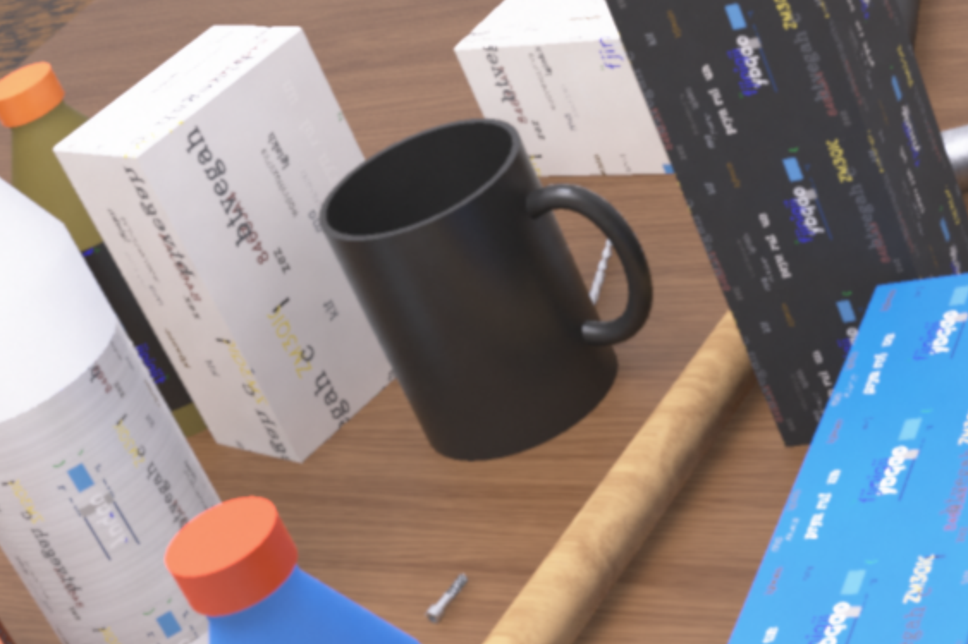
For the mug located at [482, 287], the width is 109 millimetres.
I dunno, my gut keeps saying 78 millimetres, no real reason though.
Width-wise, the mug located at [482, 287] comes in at 109 millimetres.
